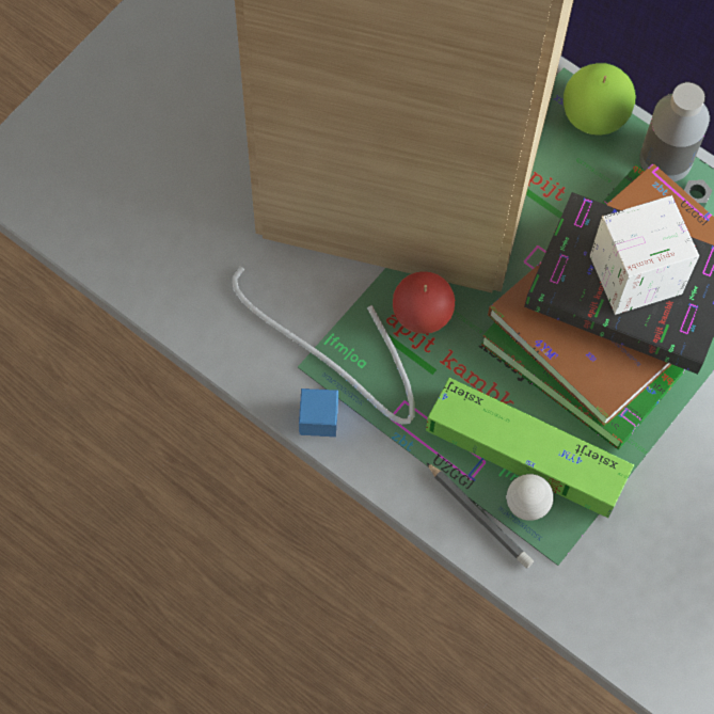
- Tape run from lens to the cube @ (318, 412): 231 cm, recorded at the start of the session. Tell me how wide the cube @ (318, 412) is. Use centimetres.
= 5
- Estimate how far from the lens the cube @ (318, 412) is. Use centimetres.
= 231
